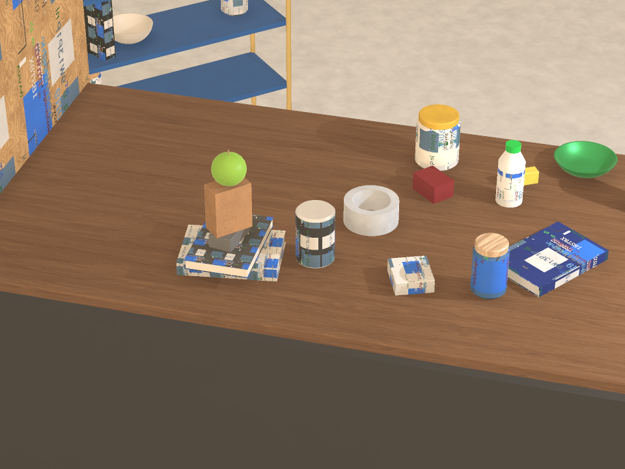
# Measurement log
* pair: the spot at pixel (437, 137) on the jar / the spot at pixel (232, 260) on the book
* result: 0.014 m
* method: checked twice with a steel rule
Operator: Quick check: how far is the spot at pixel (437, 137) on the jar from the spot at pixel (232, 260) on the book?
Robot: 0.014 m can't be right. It looks like about 0.55 m.
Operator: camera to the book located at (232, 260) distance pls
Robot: 2.98 m
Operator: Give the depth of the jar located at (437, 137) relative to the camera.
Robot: 3.28 m
